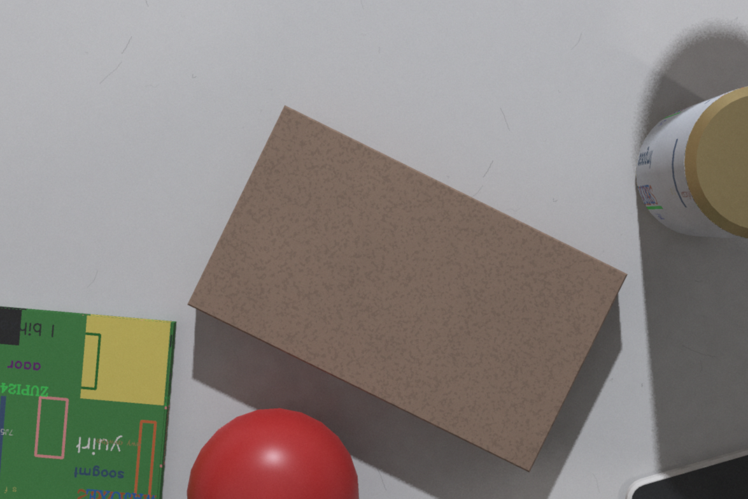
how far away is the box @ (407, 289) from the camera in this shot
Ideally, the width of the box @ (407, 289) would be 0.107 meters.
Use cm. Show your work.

Real size ≈ 10.9 cm
Edges: (358, 388), (456, 189)
Size in the image = √((456 - 358)² + (388 - 189)²) = 222 px
Focal length ≈ 1350 px
Depth = focal length · real size / size in the image = 1350 · 10.9 / 222 = 66.3 cm
